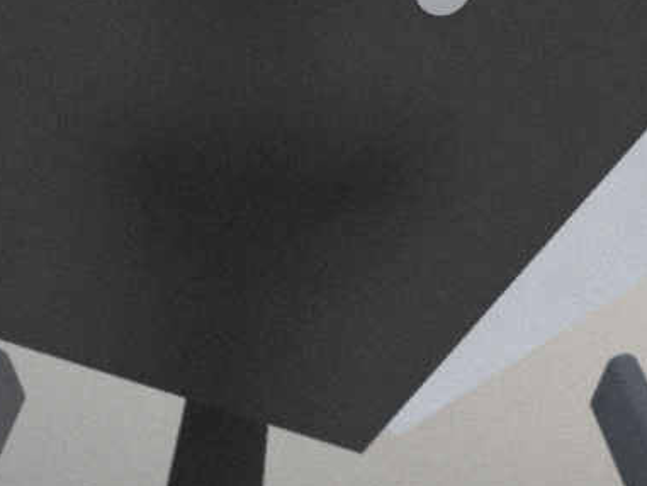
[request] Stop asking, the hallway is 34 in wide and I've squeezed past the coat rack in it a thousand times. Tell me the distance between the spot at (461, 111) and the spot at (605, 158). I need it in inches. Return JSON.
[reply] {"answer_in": 2.6}
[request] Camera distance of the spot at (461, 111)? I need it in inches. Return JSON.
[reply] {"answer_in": 10.3}
